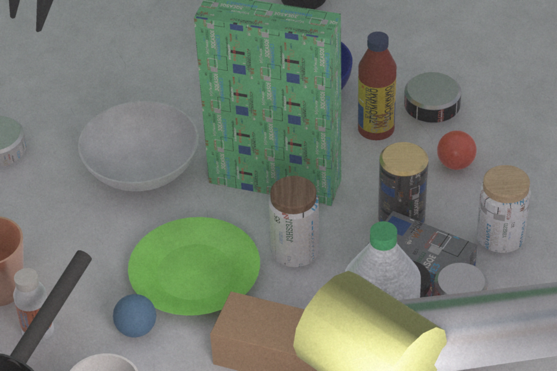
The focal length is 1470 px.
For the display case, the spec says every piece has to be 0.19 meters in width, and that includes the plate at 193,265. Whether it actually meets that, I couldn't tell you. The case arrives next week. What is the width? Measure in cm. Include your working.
Depth ≈ 198.9 cm
Edges: (128, 266), (260, 266)
Size in pixels = 260 - 128 = 132 px
Physical size = depth · size in pixels / focal length = 198.9 · 132 / 1470 = 17.9 cm
